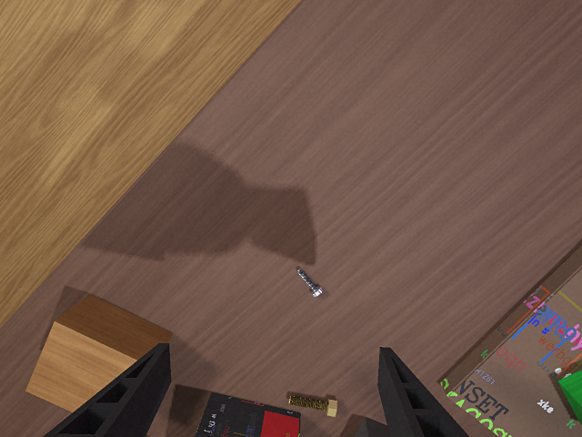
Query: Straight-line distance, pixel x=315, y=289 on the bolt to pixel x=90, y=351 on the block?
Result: 12.6 cm.
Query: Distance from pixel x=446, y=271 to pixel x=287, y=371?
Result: 11.6 cm.
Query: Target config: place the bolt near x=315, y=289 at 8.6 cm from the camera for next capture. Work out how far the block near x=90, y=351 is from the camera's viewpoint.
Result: 22.7 cm.
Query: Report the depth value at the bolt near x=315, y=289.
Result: 24.8 cm.
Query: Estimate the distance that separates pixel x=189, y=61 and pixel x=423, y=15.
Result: 71.5 cm.
